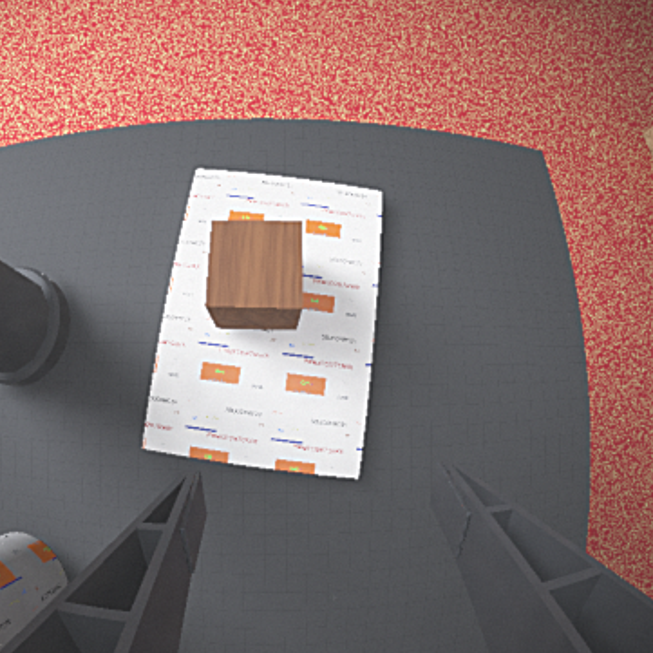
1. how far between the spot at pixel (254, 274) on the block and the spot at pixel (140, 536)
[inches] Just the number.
6.5
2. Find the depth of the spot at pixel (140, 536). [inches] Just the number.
3.3
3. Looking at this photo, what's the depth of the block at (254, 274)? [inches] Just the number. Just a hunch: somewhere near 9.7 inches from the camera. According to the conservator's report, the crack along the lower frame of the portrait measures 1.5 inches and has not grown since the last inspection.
9
